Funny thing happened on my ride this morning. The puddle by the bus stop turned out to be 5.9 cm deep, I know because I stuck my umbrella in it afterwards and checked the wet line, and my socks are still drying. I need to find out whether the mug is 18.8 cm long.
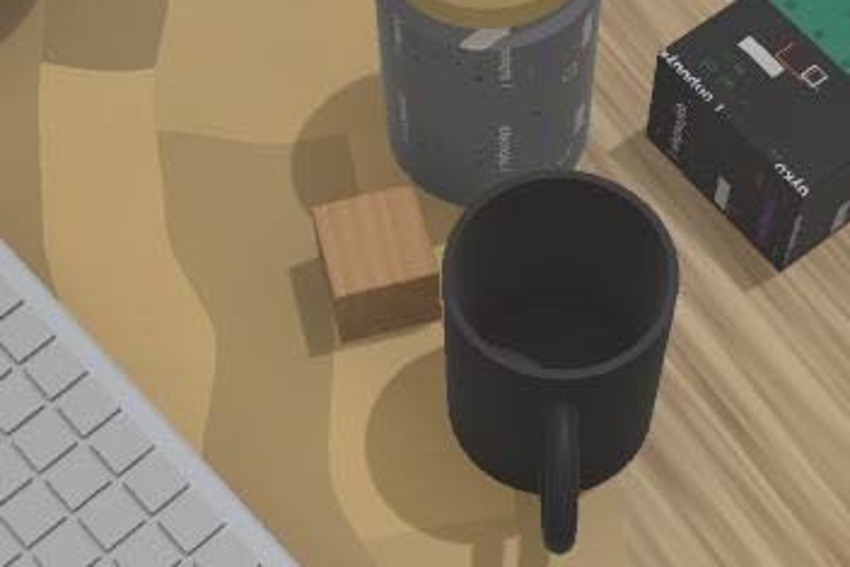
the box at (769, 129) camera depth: 61.8 cm.
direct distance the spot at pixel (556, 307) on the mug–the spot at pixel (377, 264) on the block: 6.9 cm.
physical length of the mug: 11.9 cm.
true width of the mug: 6.8 cm.
